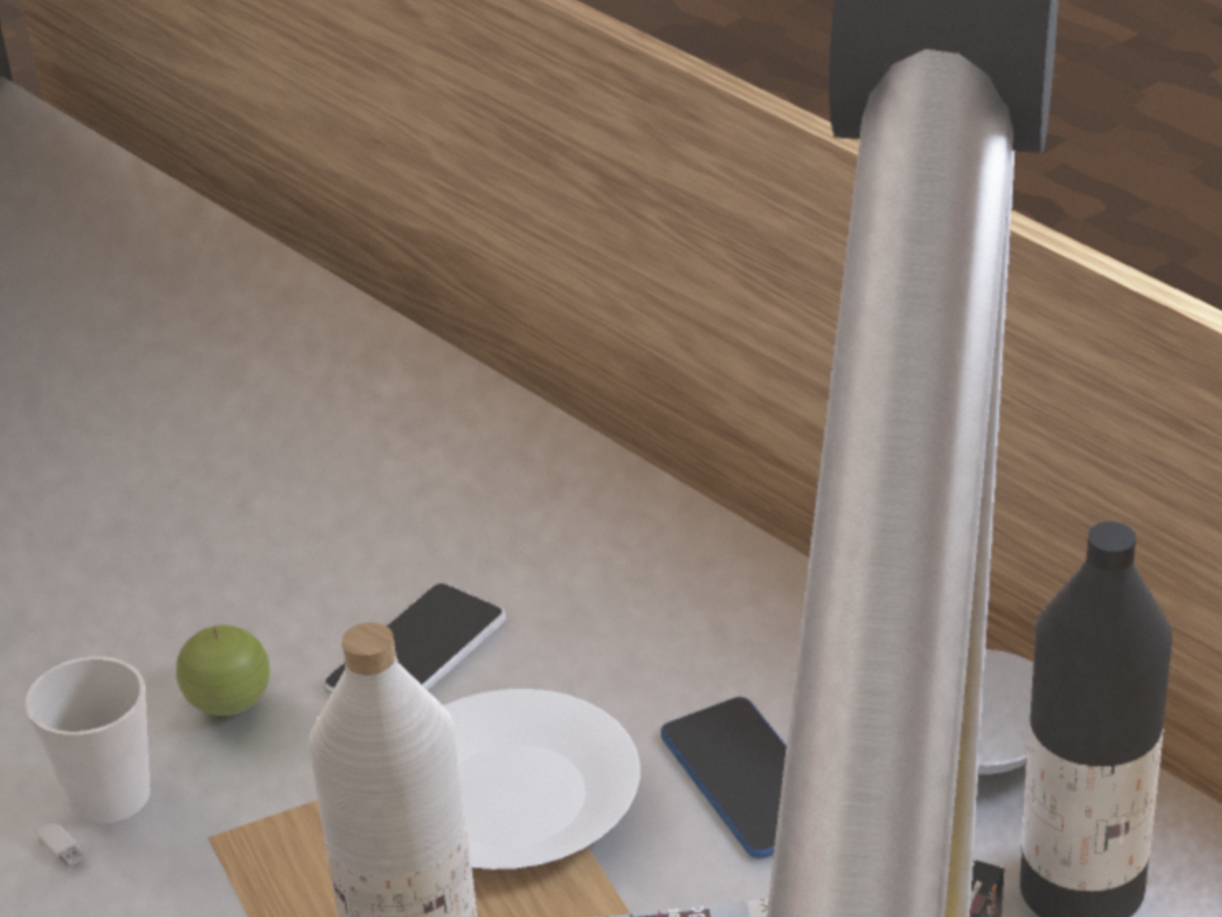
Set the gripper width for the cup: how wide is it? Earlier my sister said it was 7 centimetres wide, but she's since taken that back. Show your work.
Distance ≈ 187.9 cm
Endpoints: (42, 742), (146, 736)
Apparent size = √((146 − 42)² + (742 − 736)²) = 104 px
Focal length ≈ 2720 px
Physical size = distance × apparent size ÷ focal length = 187.9 × 104 ÷ 2720 = 7.2 cm
